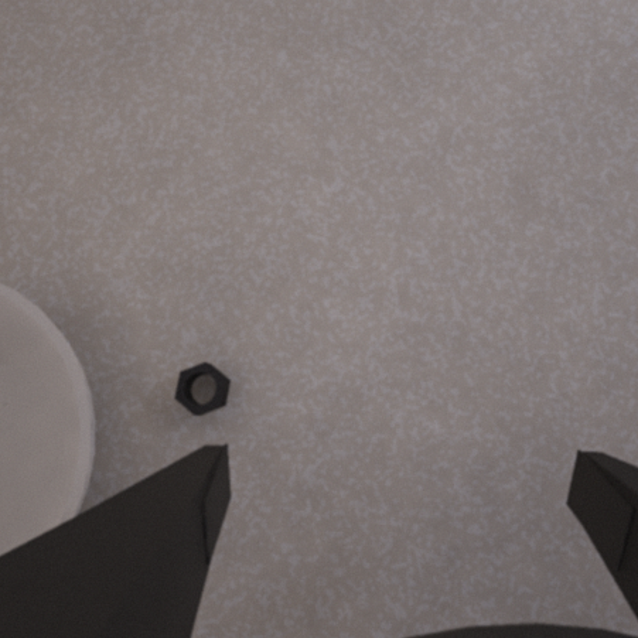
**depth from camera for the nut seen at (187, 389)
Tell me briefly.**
Roughly 15.5 centimeters.

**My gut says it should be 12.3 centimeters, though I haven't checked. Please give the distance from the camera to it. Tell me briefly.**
15.5 centimeters.

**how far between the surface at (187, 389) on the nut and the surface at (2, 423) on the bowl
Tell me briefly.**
Somewhere around 6.5 centimeters.

